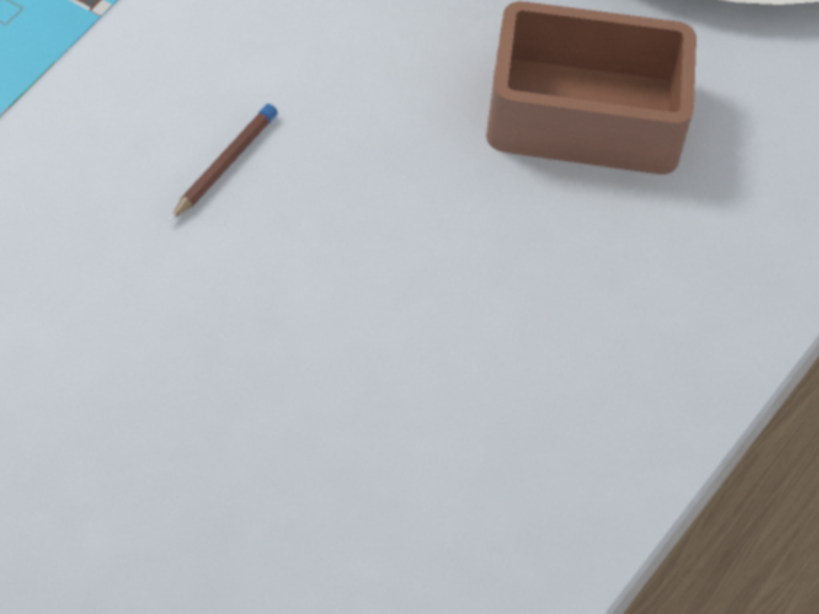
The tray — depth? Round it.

The camera is 99 cm from the tray.

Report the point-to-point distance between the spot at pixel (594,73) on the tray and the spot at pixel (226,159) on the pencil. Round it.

Around 19 cm, point to point.

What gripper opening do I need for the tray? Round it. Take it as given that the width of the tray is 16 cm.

16 cm wide.

